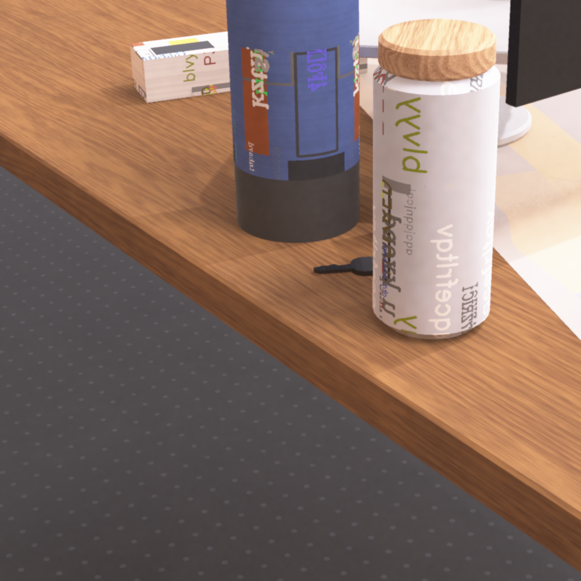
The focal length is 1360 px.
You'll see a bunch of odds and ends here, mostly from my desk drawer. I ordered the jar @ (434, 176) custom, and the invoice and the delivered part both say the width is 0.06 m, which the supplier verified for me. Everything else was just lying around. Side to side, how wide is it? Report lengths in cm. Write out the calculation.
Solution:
Physical size = 6.0 cm (from the question)
Answer: 6.0 cm
